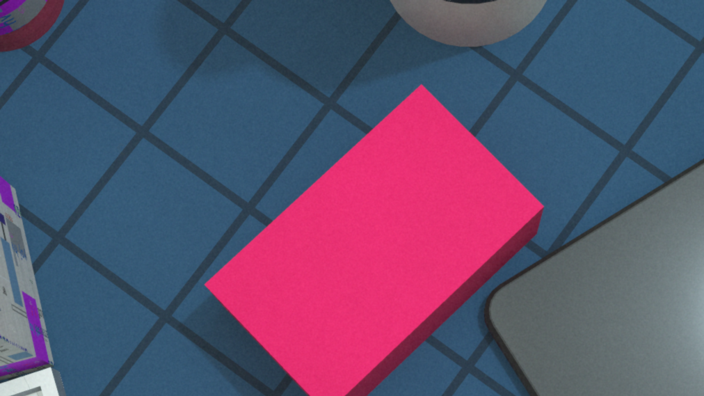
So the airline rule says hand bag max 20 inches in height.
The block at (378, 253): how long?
3.6 inches.
